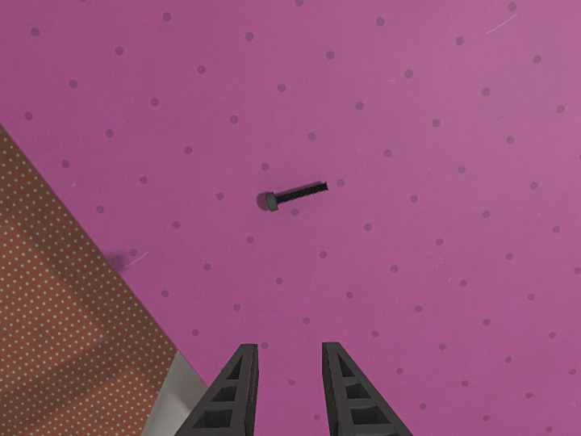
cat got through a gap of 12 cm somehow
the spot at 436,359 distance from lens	40 cm
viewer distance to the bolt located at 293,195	35 cm
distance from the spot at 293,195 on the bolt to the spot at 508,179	18 cm
